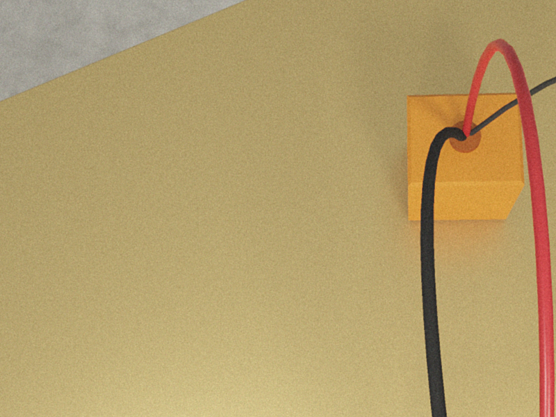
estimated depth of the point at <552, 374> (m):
0.242
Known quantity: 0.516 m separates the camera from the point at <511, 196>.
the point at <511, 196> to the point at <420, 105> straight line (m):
0.085
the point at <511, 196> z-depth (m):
0.516
